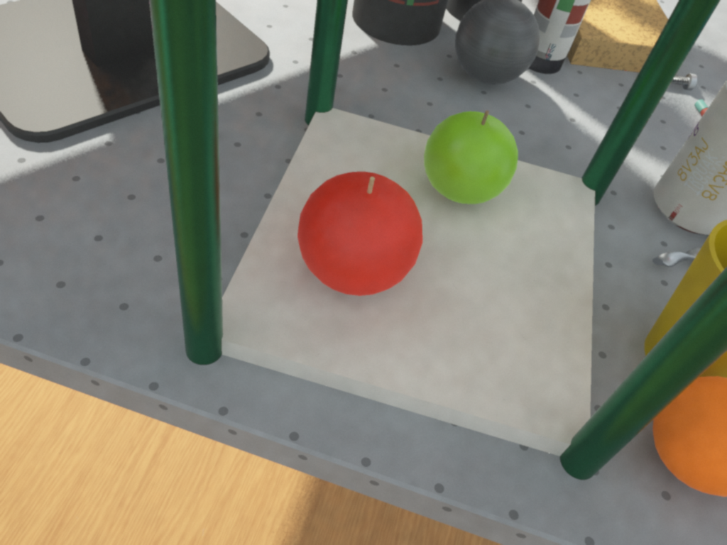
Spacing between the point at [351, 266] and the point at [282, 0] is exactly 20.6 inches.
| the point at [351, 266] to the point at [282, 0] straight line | 20.6 inches |
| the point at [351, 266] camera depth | 19 inches |
